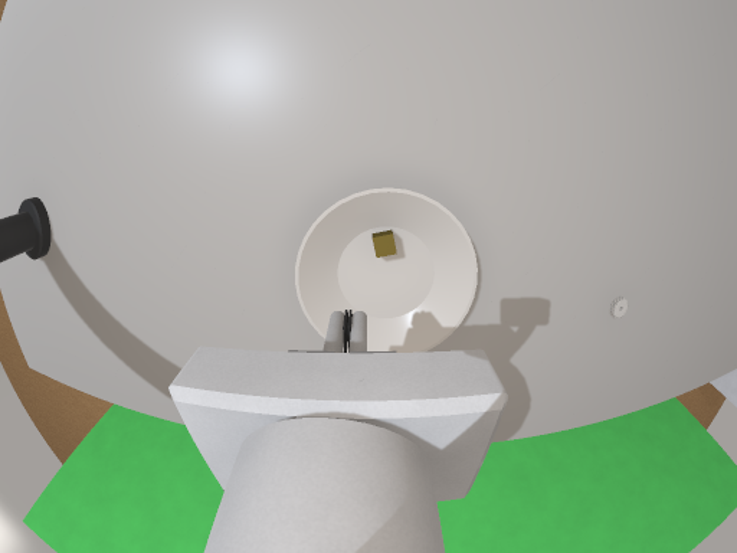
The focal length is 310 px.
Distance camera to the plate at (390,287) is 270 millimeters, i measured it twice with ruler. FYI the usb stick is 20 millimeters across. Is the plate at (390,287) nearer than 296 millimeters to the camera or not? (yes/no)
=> Yes.
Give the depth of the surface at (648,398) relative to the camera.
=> The camera is 338 millimeters from the surface at (648,398).
